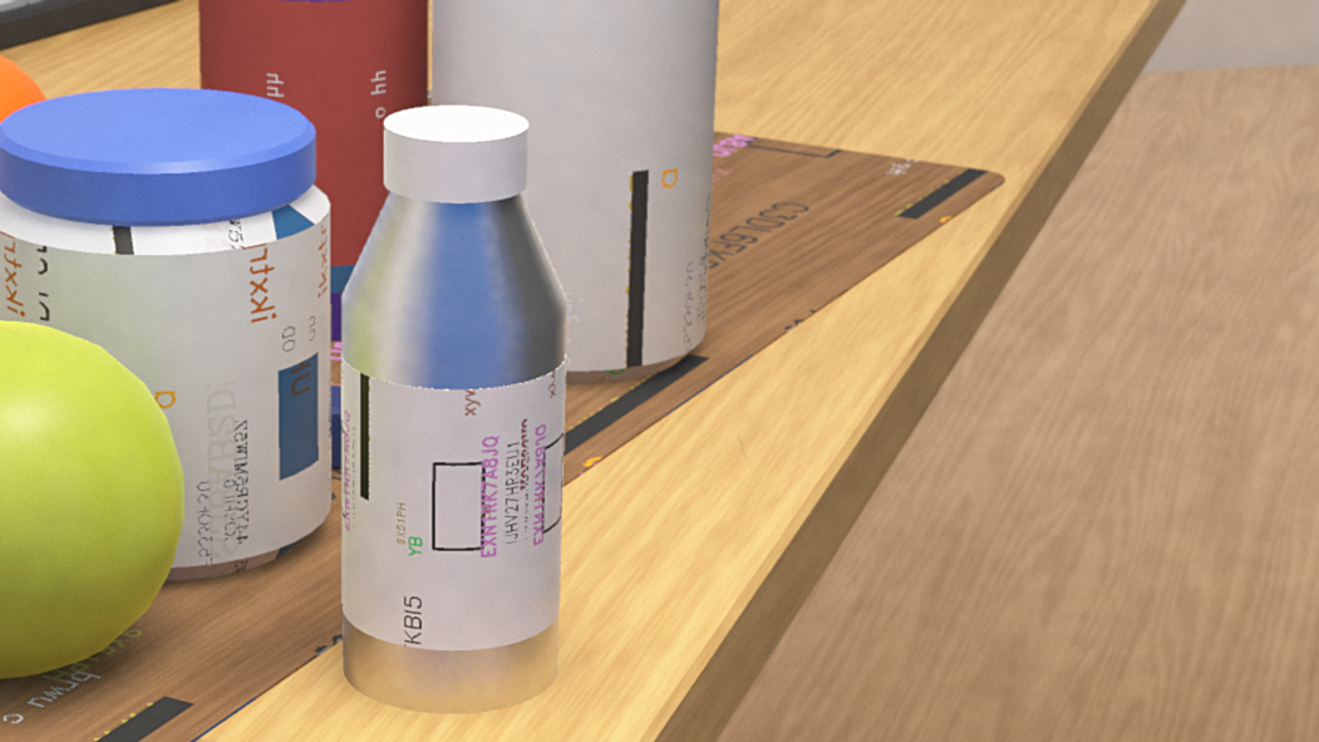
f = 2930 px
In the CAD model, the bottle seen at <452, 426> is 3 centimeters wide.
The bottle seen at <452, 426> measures 3 centimeters across.
